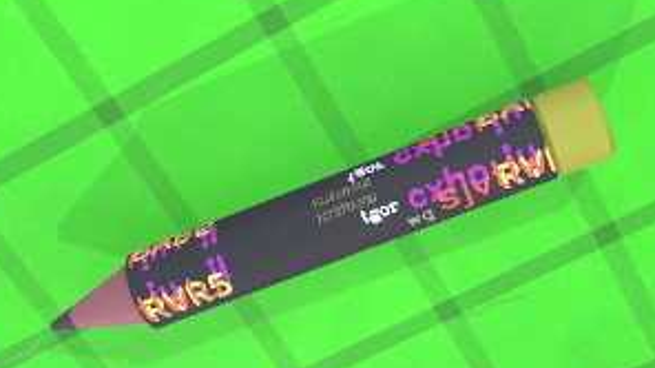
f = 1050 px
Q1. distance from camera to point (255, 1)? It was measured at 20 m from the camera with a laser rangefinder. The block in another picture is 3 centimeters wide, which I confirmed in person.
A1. That 20 m doesn't fit this picture. I'd estimate 20 centimeters.

